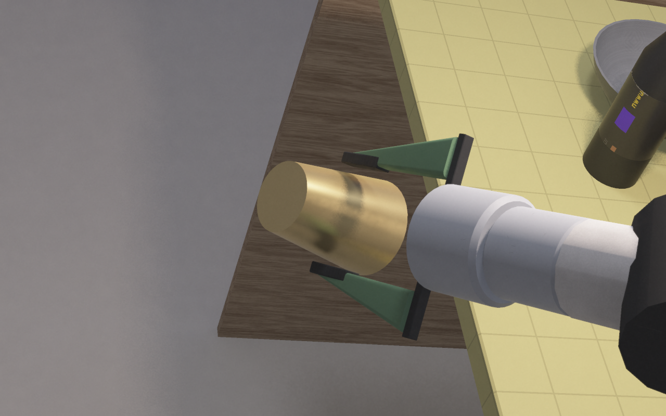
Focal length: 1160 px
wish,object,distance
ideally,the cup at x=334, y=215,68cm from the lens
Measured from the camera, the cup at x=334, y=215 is 78.3cm away.
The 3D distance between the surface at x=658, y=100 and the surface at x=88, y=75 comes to 156.6cm.
